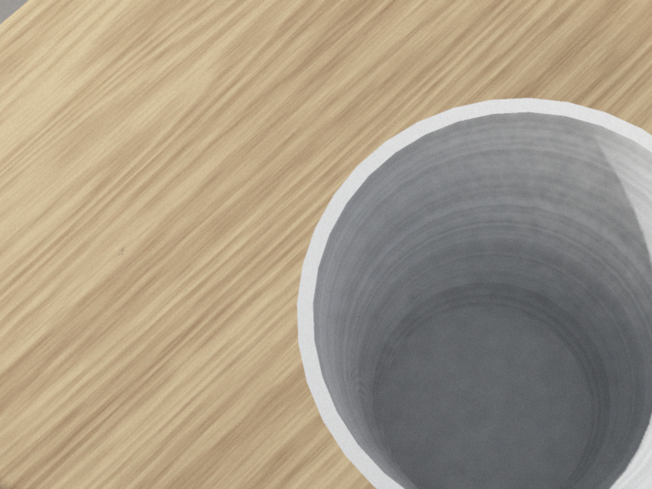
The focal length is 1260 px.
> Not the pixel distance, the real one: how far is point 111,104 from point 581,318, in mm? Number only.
148
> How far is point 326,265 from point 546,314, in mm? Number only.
104
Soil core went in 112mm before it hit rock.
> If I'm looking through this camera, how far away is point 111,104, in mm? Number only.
366
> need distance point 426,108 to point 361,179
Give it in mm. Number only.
122
